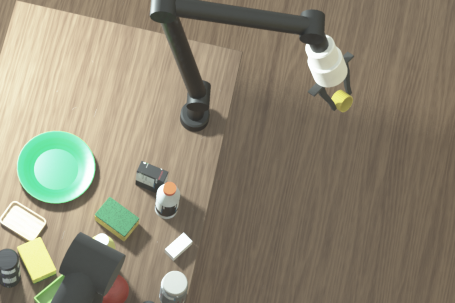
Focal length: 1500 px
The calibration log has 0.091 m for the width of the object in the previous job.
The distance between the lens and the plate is 3.56 m.
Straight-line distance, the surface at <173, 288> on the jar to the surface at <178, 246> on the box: 0.15 m.
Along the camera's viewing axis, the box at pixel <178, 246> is 3.49 m out.
